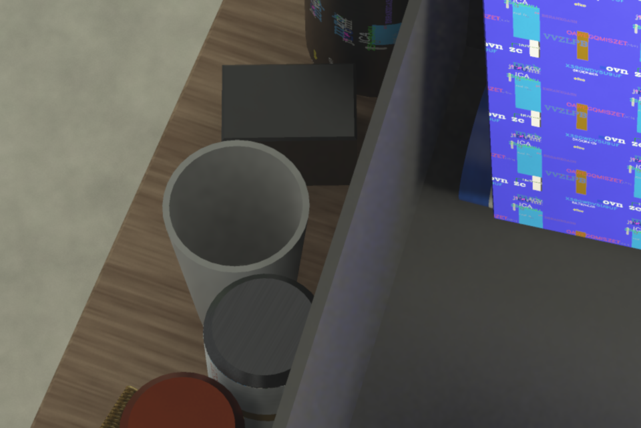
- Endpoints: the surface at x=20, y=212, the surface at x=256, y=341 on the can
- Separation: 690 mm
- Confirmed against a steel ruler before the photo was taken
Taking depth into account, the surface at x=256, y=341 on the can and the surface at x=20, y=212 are 690 mm apart.
